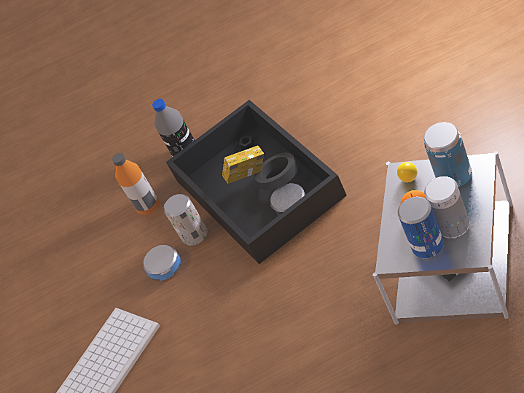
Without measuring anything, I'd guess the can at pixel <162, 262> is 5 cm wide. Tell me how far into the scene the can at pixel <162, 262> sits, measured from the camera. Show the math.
True size: about 8.6 cm
Edge pixels: (148, 275), (175, 249)
Apparent size = sqrt((175 - 148)^2 + (275 - 249)^2) = 37 px
Focal length: about 1230 px
Distance from the camera = focal length * true size / apparent size = 1230 * 8.6 / 37 = 285.9 cm
